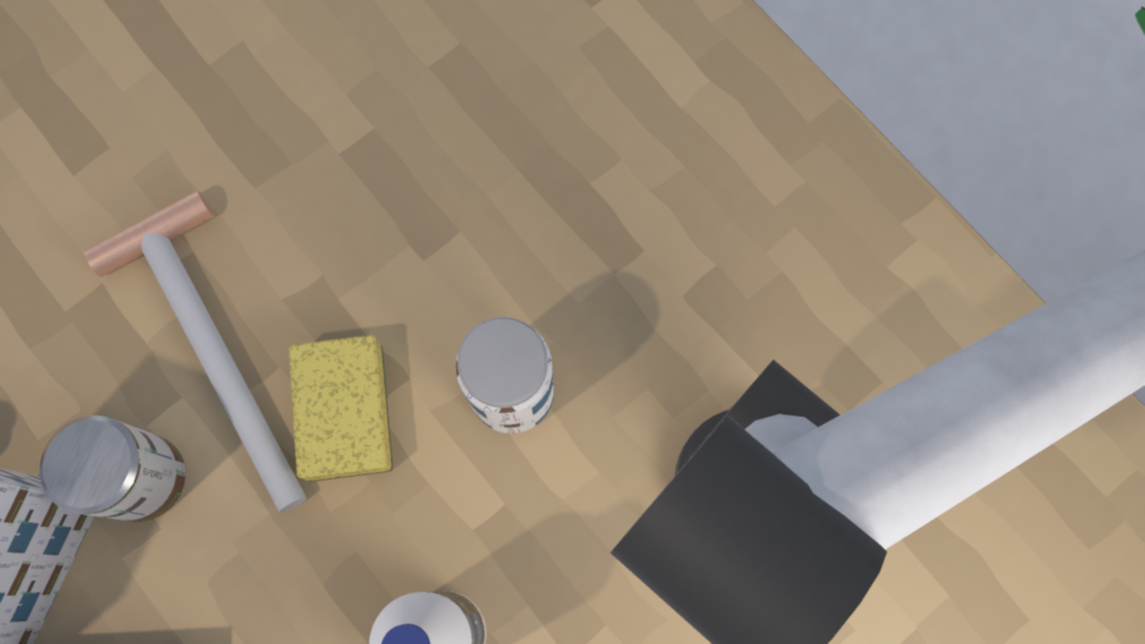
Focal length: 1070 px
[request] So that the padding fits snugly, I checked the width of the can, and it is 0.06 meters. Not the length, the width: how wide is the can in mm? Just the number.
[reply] 60
